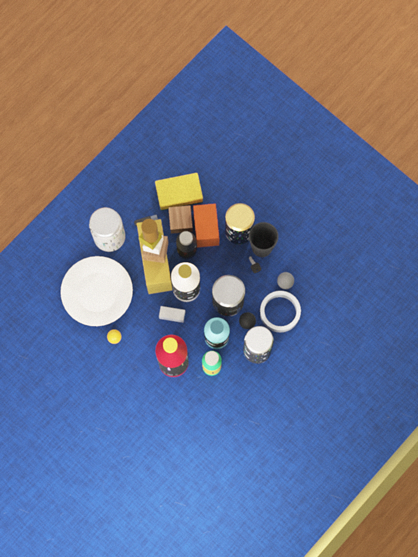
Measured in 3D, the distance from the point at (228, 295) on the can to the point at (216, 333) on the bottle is 9 centimetres.
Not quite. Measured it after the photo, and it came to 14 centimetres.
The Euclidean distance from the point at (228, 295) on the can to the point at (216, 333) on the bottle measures 14 centimetres.
